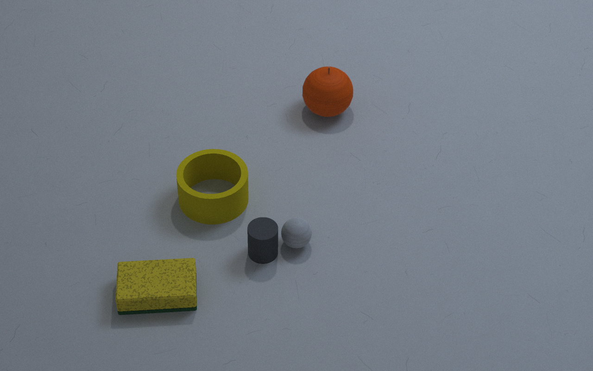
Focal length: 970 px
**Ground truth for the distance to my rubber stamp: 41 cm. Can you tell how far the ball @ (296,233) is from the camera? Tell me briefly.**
About 121.7 cm from the camera.

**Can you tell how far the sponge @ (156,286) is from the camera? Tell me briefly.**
It's about 115.9 cm away.

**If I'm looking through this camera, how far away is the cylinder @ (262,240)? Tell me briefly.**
Around 119.4 cm.

